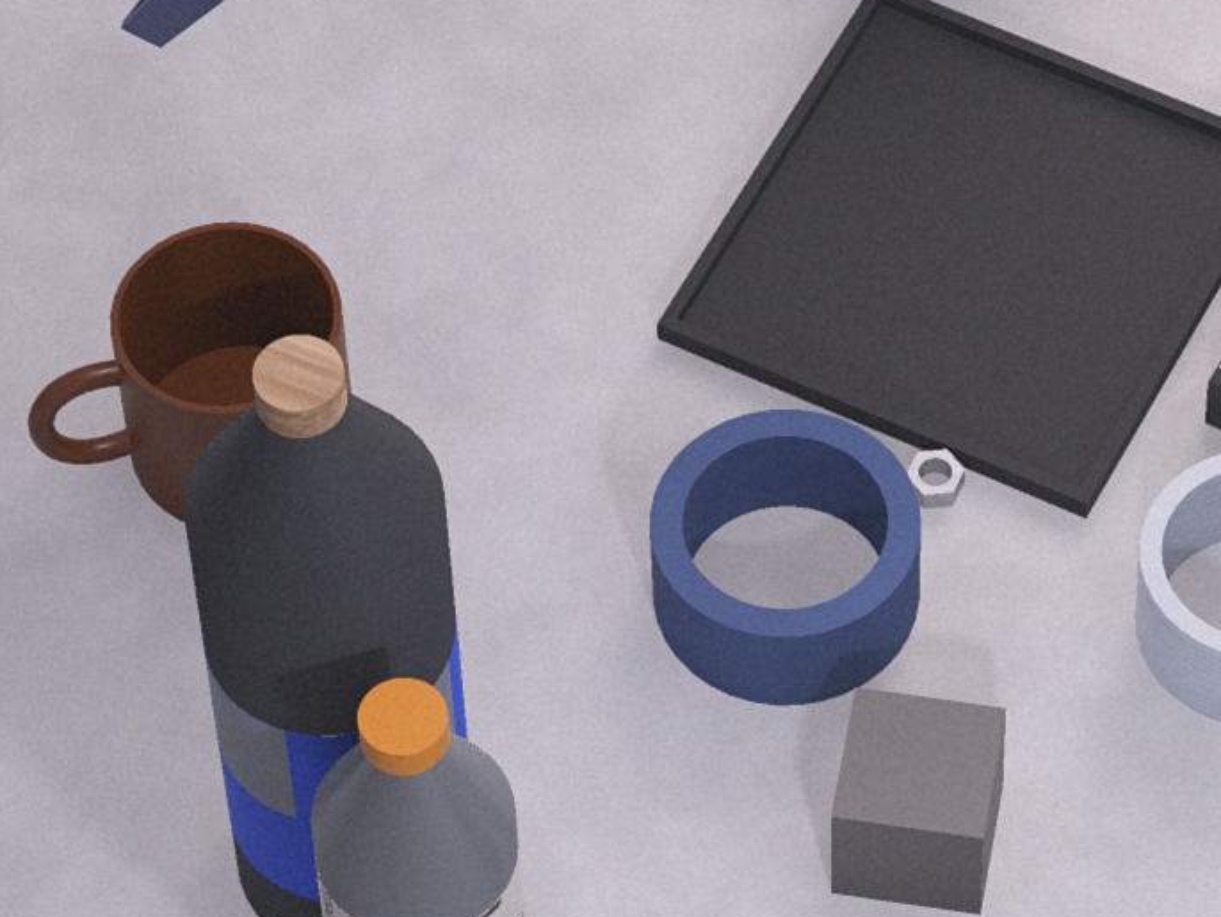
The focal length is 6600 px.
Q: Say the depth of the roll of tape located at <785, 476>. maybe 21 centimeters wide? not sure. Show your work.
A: Actual size ≈ 9.8 cm
Endpoints: (652, 557), (919, 557)
Size in pixels = 919 - 652 = 267 px
Distance = focal length * actual size / size in pixels = 6600 * 9.8 / 267 = 242.2 cm
